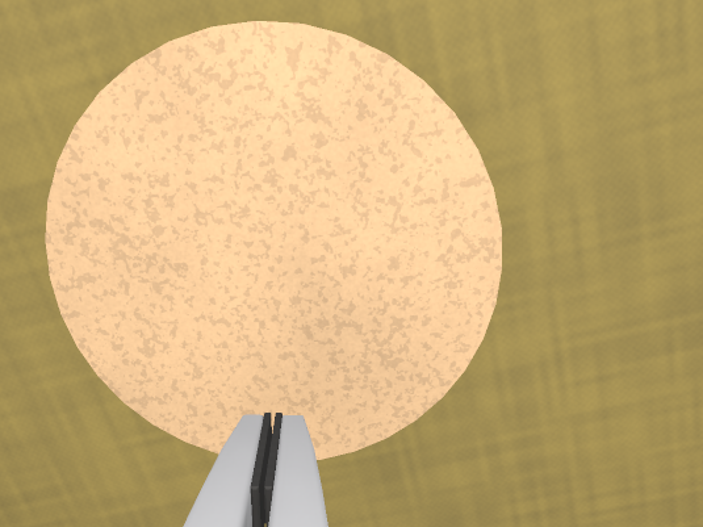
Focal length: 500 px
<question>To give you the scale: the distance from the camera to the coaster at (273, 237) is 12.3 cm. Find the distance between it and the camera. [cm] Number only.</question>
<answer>12.3</answer>
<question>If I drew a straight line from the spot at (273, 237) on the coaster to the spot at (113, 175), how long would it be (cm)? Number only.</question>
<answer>4.1</answer>
